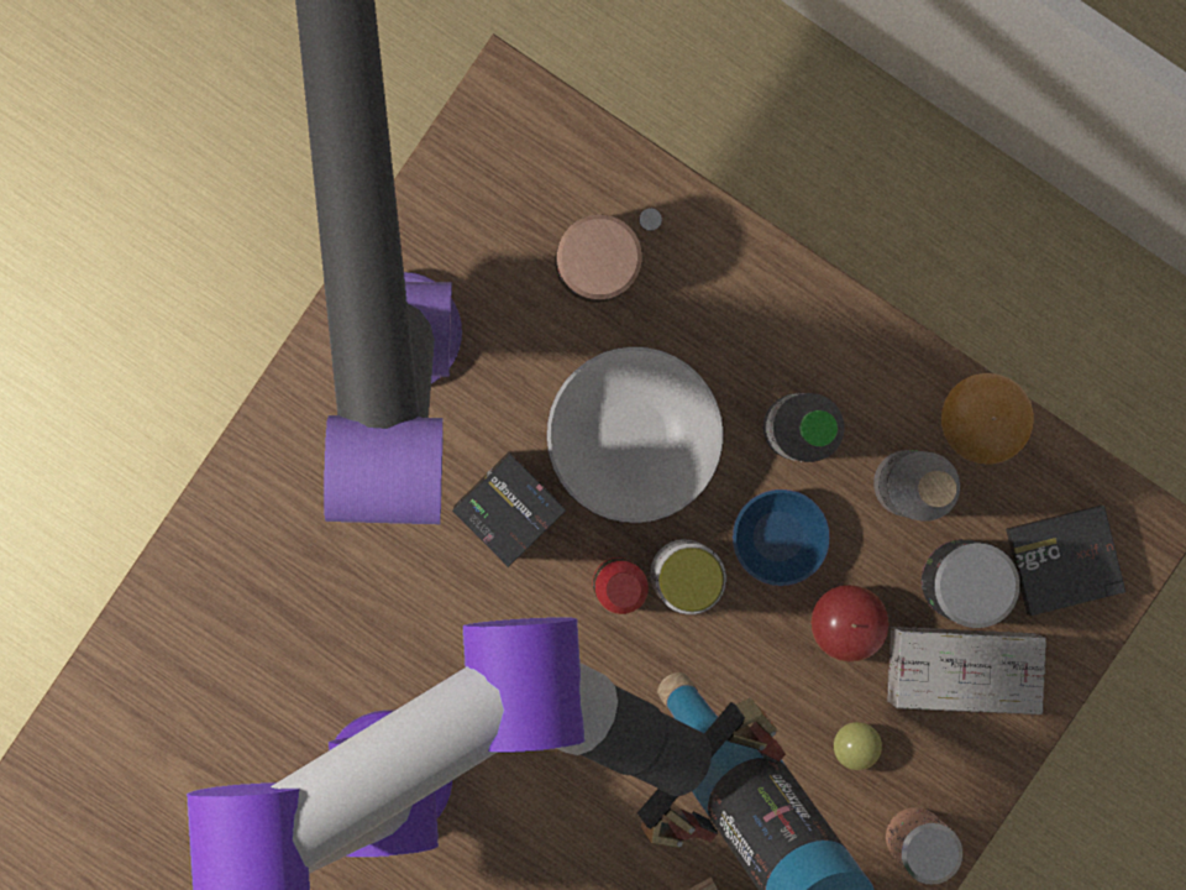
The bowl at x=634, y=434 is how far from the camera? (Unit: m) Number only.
3.32
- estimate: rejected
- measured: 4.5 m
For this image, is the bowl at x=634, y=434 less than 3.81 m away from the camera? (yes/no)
no
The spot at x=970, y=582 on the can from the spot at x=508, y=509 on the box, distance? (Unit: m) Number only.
0.57
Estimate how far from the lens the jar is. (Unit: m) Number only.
4.34
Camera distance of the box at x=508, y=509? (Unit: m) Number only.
4.24
